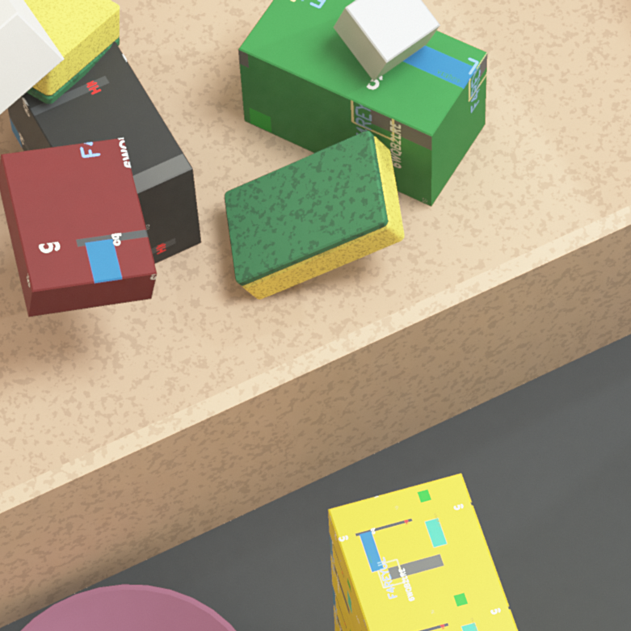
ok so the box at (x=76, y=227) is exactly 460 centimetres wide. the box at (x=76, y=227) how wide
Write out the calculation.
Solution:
460 centimetres can't be right, so I'll go by the picture.
Depth: about 165.3 cm
Edge pixels: (12, 241), (142, 211)
Size in the image = sqrt((142 - 12)^2 + (241 - 211)^2) = 133 px
Focal length: about 3070 px
Real size = depth * size in the image / focal length = 165.3 * 133 / 3070 = 7.2 cm
